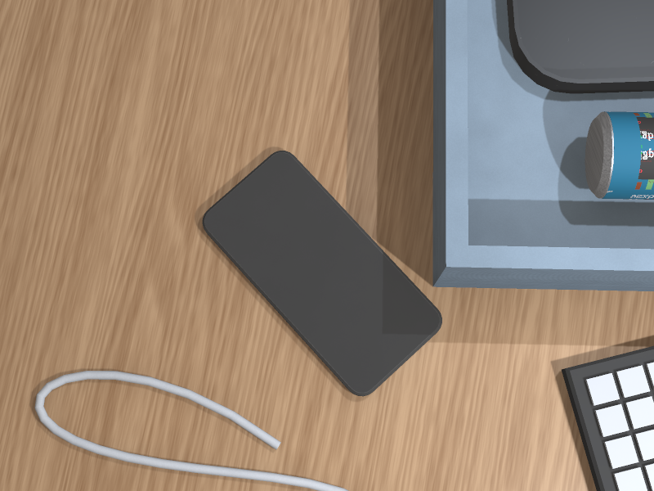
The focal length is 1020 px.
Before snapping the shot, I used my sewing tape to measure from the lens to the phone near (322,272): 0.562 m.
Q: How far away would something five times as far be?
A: 2.81 m
